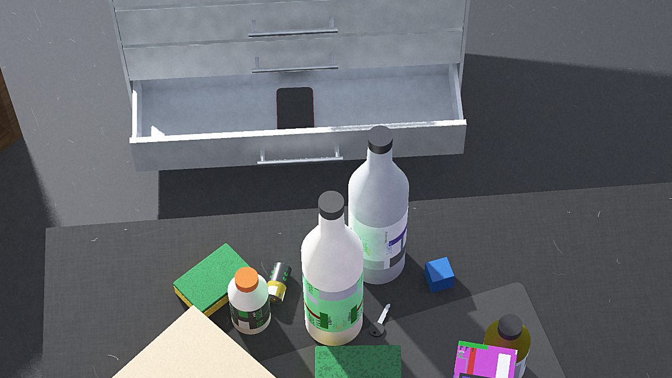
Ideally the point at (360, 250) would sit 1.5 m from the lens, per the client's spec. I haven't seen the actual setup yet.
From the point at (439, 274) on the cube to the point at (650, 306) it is 0.28 m.
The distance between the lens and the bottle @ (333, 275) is 1.83 m.
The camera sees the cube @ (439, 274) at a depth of 2.01 m.
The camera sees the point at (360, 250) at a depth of 1.84 m.
